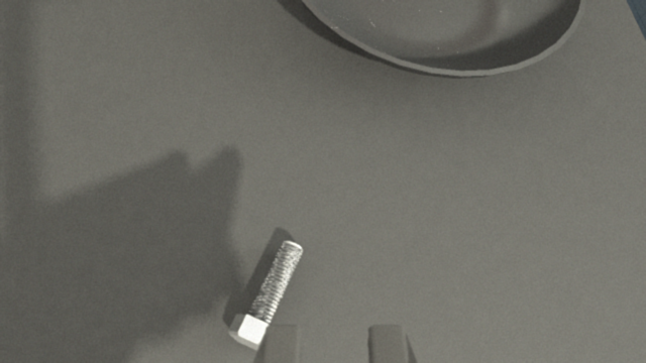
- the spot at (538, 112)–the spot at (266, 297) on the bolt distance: 18.1 cm.
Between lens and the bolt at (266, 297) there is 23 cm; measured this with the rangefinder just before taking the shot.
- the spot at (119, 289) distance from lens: 23.5 cm.
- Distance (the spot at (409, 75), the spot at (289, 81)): 6.6 cm.
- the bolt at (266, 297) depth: 23 cm.
